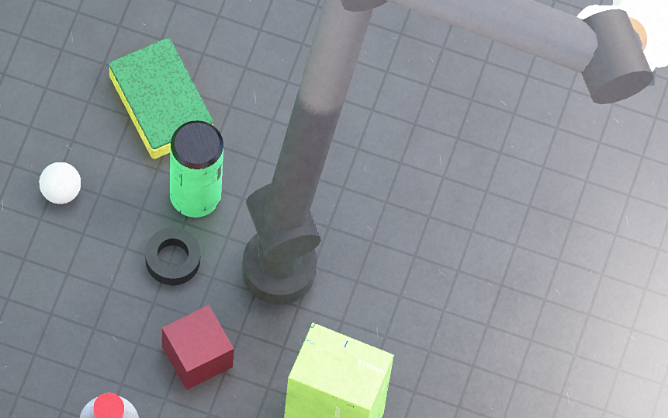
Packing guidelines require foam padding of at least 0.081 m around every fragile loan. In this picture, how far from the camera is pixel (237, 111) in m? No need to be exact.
3.9
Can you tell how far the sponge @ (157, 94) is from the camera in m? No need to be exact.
3.9
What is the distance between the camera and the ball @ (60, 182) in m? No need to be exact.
3.8
